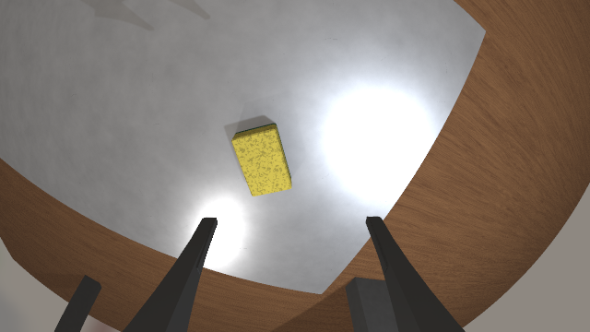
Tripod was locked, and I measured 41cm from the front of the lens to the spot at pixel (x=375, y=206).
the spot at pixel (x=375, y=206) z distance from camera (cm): 41
